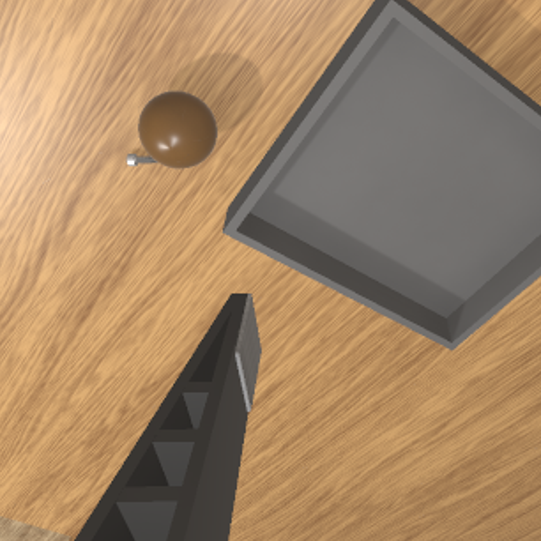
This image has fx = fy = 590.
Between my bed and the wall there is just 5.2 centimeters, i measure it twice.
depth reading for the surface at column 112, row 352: 62.5 centimeters
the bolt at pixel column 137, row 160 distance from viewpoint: 47.1 centimeters
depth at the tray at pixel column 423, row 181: 46.5 centimeters
